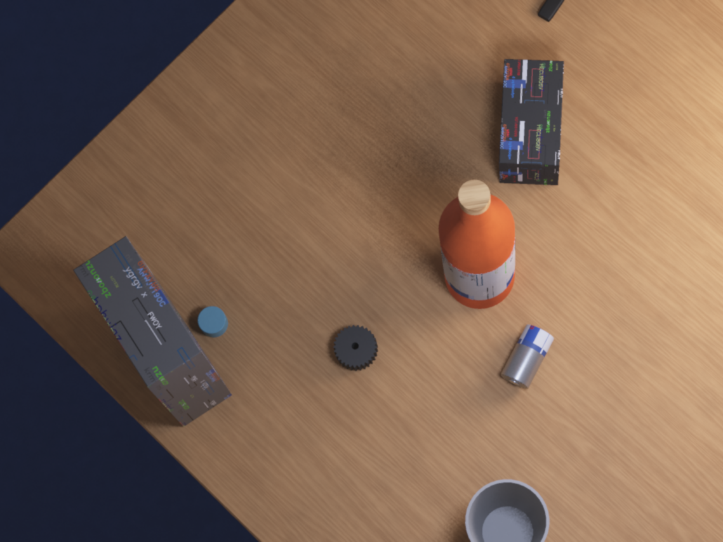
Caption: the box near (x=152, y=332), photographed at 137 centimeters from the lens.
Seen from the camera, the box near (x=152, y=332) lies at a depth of 137 centimeters.
